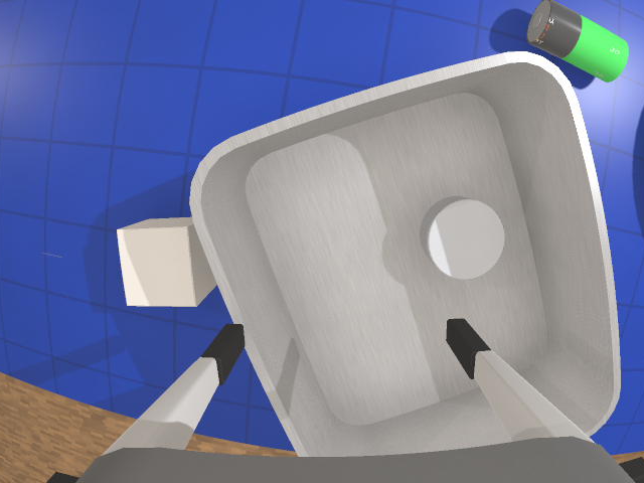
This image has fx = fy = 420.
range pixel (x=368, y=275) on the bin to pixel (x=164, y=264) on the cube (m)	0.12
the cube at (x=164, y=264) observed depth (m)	0.213
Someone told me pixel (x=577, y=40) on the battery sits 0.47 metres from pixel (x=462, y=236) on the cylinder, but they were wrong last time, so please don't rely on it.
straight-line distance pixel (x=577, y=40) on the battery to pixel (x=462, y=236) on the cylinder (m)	0.14
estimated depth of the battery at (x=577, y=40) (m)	0.194
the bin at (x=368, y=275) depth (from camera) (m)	0.252
